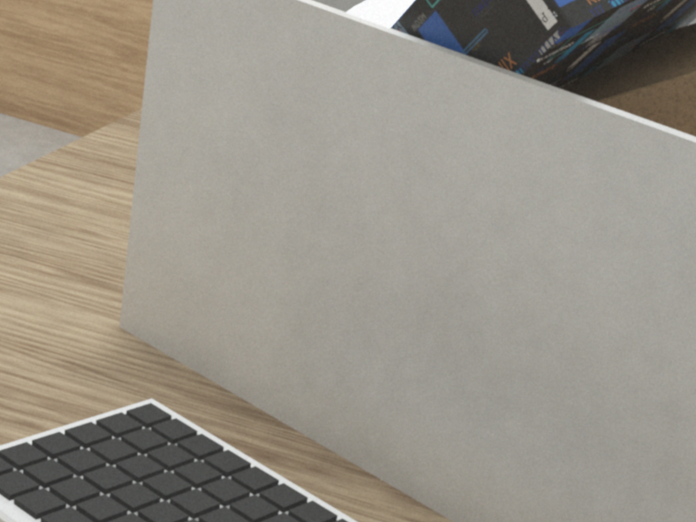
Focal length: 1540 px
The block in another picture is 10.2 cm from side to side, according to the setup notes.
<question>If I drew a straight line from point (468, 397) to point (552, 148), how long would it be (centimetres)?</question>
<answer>13.1 cm</answer>
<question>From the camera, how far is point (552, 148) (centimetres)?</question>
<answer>66.9 cm</answer>
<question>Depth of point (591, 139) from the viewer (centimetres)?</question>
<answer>65.4 cm</answer>
